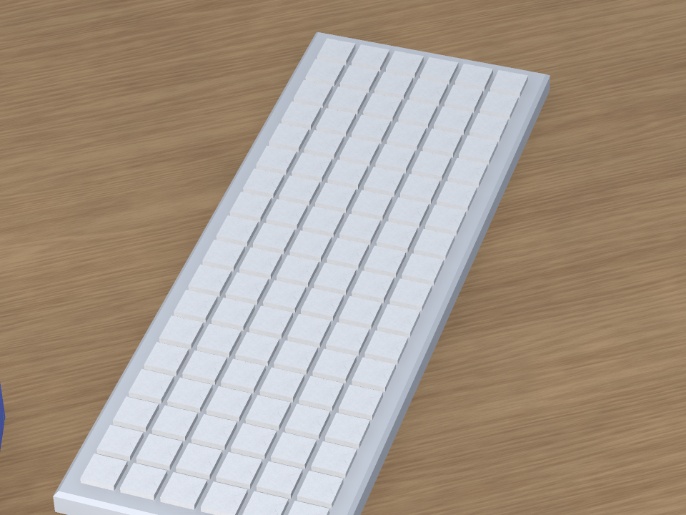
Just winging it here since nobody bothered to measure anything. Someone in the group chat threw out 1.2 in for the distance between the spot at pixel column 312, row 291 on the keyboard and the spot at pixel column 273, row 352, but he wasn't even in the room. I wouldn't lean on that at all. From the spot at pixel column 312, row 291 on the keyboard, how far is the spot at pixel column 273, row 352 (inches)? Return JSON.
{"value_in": 1.7}
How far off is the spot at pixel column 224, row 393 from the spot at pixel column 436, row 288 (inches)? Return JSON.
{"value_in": 4.8}
